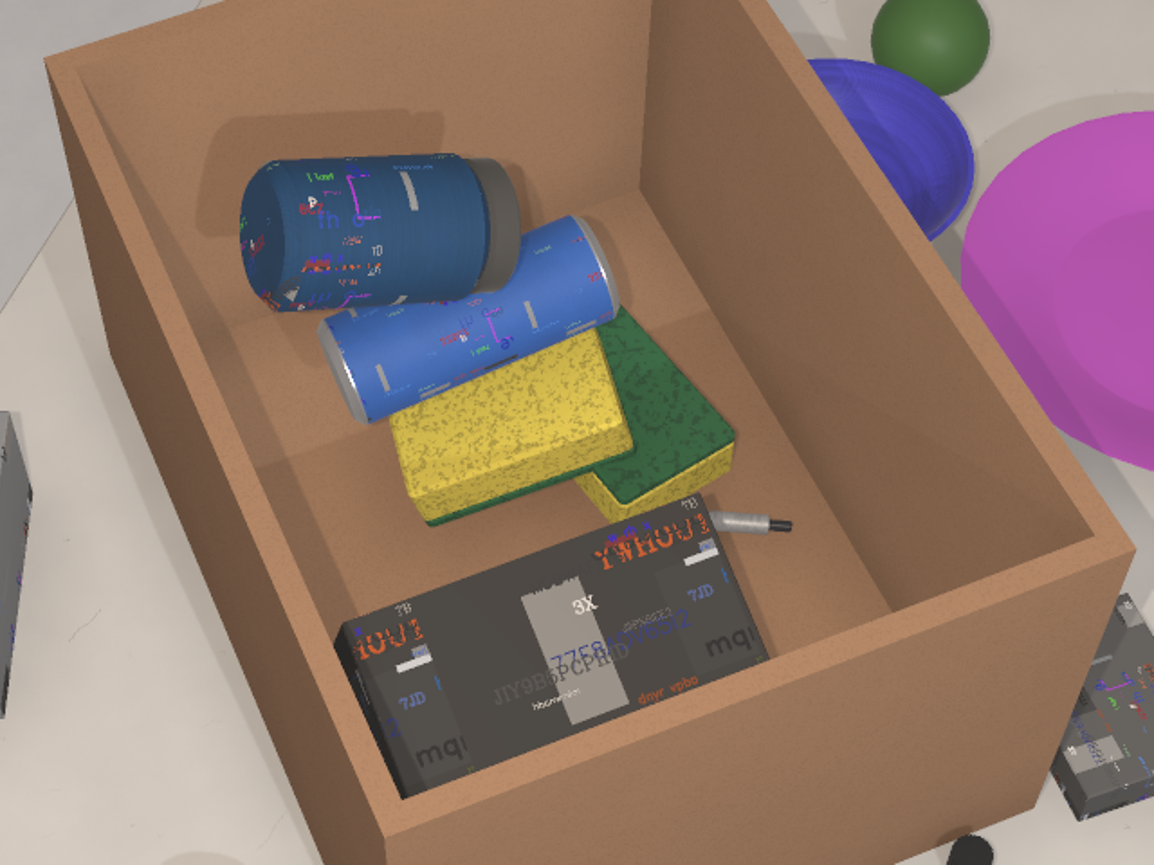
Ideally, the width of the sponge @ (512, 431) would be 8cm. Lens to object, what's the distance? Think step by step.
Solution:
Physical span ≈ 5.9 cm
Opposite edges: (489, 374), (531, 491)
Span in pixels = √((531 − 489)² + (491 − 374)²) = 124 px
Focal length ≈ 2500 px
Distance from the camera = focal length × physical span / span in pixels = 2500 × 5.9 / 124 = 119.0 cm
